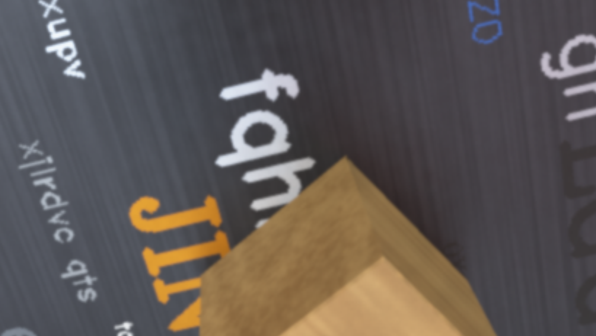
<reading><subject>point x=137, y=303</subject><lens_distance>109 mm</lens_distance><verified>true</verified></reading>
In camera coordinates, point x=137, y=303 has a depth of 109 mm.
